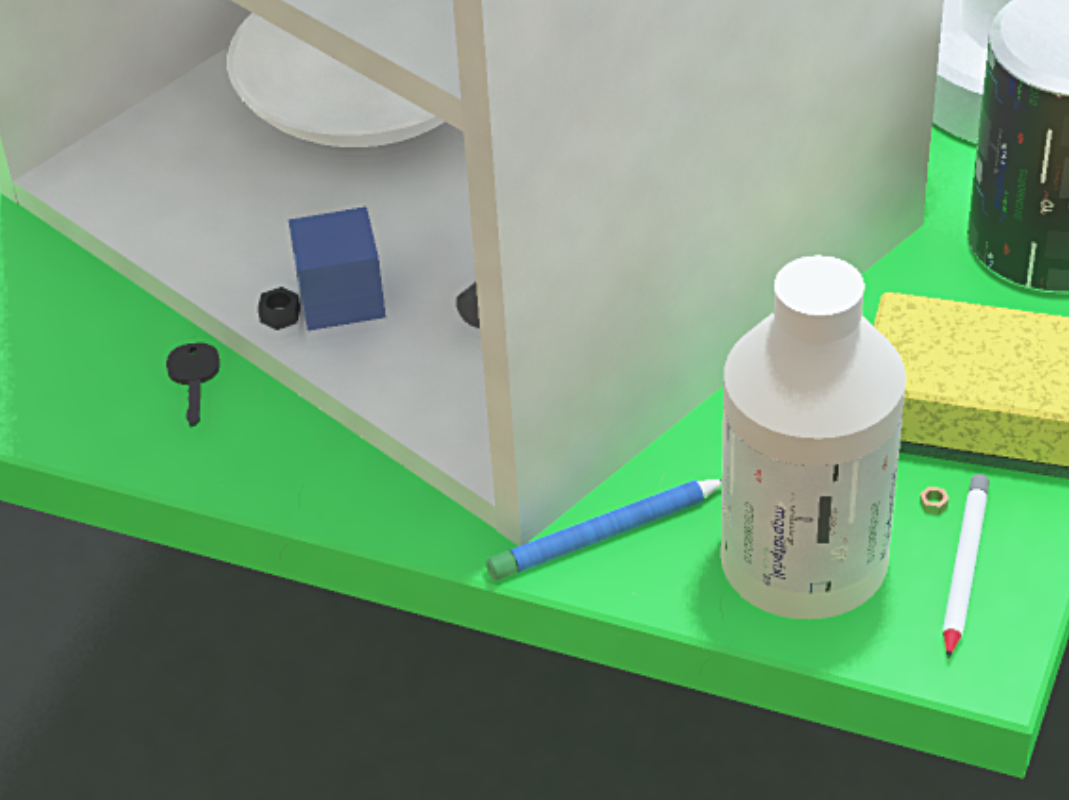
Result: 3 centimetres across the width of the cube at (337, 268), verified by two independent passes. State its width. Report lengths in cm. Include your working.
Actual size = 3.0 cm (from the question)
Answer: 3.0 cm
